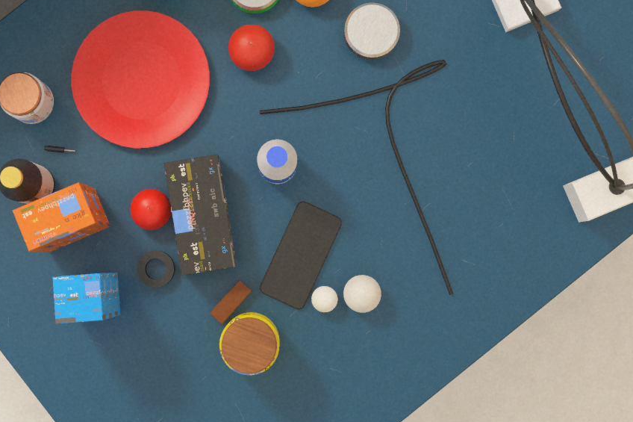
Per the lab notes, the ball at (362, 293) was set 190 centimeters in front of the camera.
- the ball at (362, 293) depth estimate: 190 centimeters
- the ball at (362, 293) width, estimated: 5 centimeters
